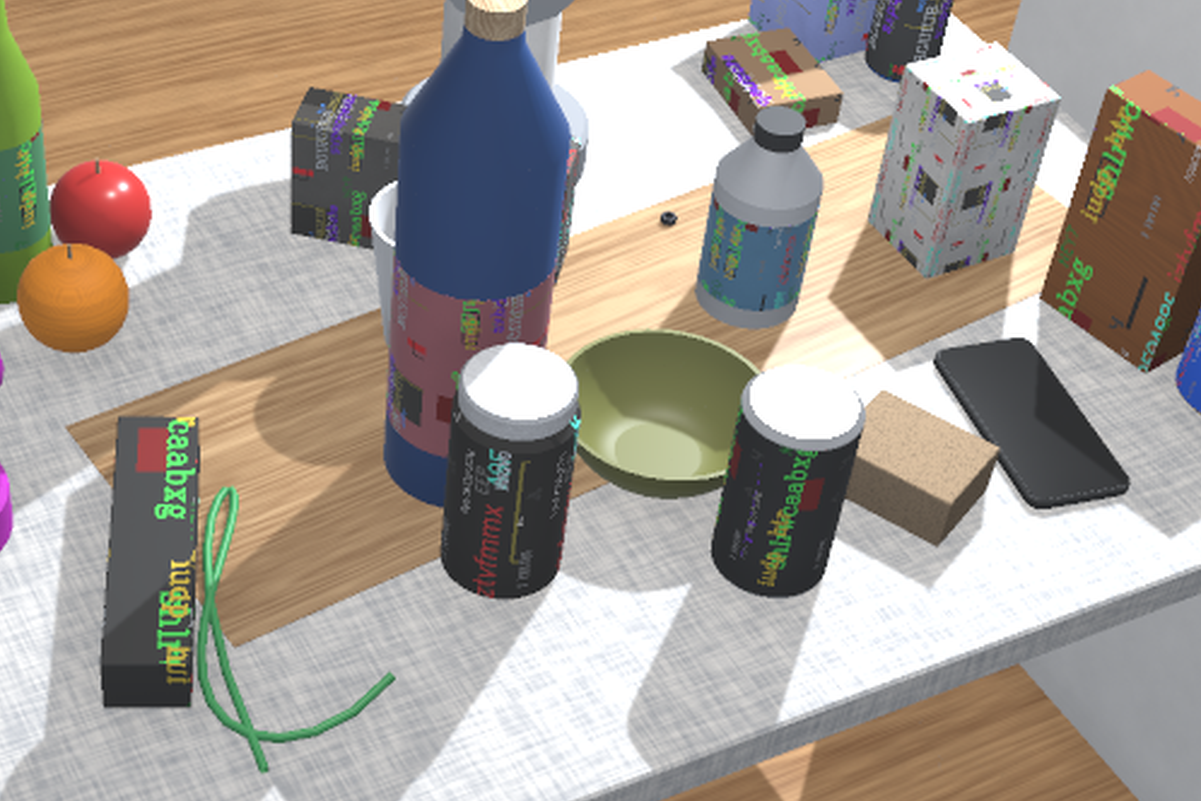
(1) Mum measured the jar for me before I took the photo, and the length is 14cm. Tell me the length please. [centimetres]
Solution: 14
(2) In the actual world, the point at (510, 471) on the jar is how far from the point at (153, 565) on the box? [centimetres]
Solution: 19.6
